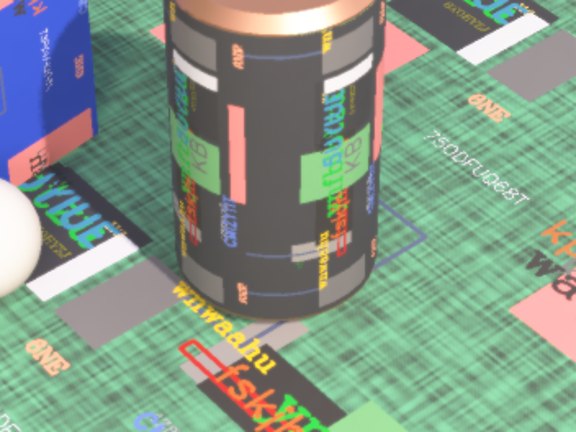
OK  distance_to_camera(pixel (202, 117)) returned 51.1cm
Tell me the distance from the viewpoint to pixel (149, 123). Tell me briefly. Along the camera's viewing axis, pixel (149, 123) is 61.7cm out.
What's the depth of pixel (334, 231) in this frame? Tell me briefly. Along the camera's viewing axis, pixel (334, 231) is 53.4cm out.
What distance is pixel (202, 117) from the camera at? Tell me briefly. The camera is separated from pixel (202, 117) by 51.1cm.
